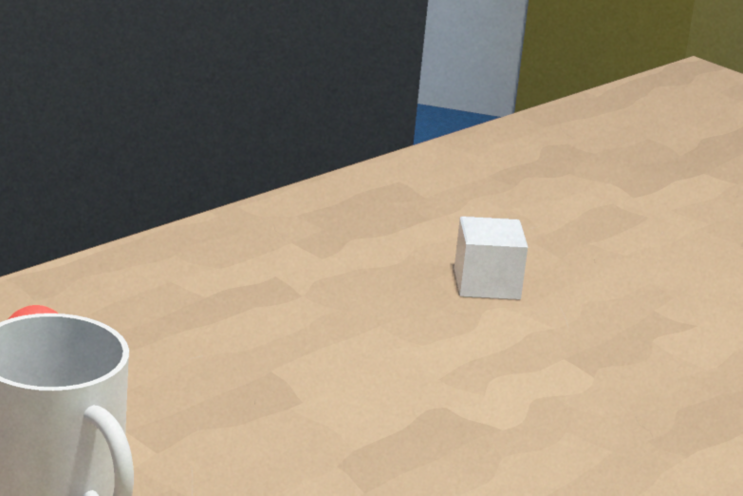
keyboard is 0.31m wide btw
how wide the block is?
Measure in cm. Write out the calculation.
Depth ~ 127.6 cm
Opposite edges: (455, 256), (525, 260)
Apparent size = sqrt((525 - 455)**2 + (260 - 256)**2) = 70 px
Focal length ~ 1870 px
Actual size = depth * apparent size / focal length = 127.6 * 70 / 1870 = 4.8 cm
